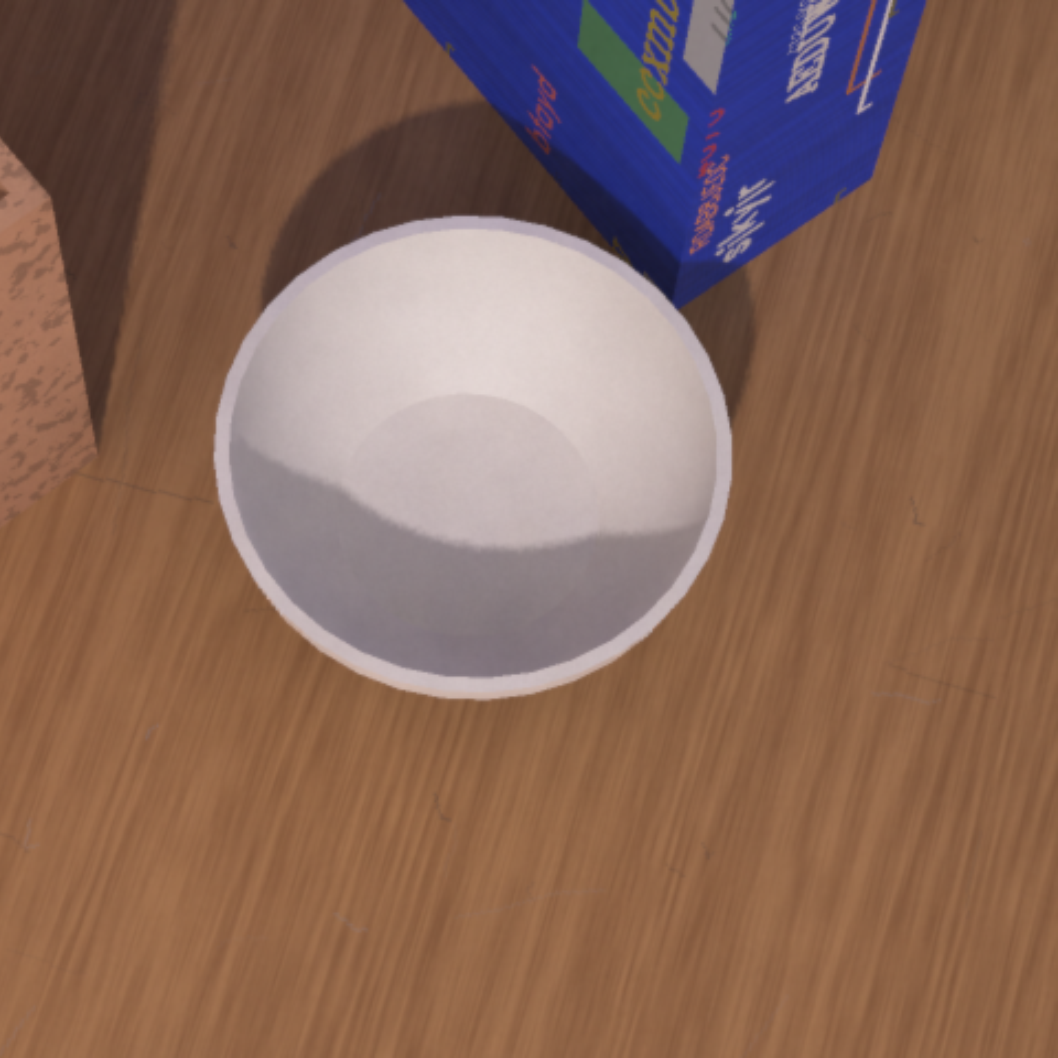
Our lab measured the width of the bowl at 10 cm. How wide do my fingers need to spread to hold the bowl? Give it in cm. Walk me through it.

Physical size = 10.0 cm (from the question)
There's nothing to calculate: the width is 10.0 cm.
